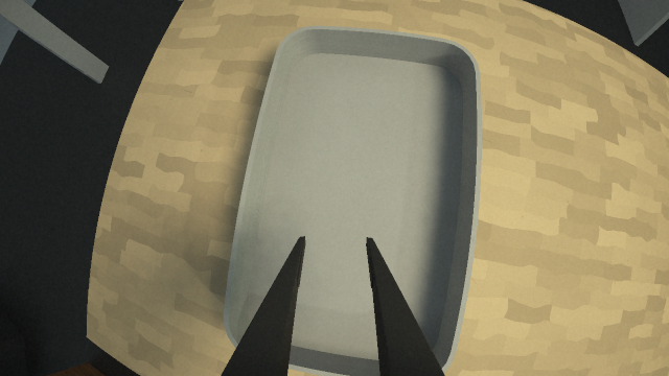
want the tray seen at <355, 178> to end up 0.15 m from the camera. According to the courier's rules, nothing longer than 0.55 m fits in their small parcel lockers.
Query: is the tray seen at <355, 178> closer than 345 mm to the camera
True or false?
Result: True
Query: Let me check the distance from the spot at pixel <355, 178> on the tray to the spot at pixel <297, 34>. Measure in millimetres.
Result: 133 mm
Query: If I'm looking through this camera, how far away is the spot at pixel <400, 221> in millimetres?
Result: 227 mm
